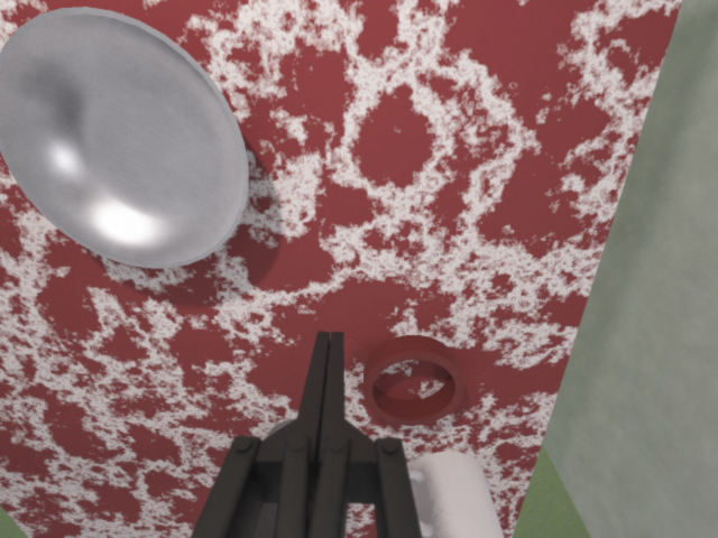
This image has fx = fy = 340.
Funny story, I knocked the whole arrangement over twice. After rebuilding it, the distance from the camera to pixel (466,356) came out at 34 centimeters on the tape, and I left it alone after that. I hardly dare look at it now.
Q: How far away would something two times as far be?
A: 68 centimeters
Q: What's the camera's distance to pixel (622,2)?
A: 21.1 centimeters
